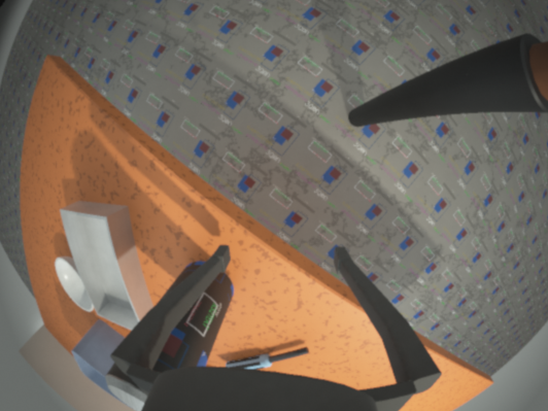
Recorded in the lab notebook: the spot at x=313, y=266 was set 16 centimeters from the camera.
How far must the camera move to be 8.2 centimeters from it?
7.8 centimeters

